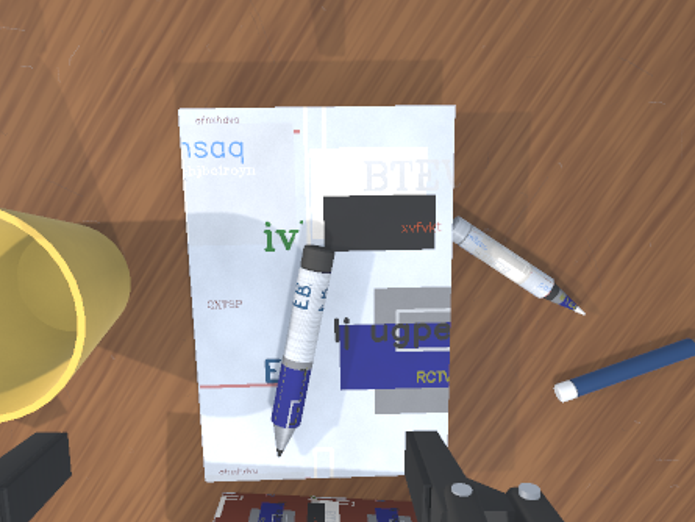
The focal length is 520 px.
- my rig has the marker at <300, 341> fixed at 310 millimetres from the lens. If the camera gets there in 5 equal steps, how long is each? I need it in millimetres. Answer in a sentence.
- Going by the figure you gave, it's 62 millimetres.
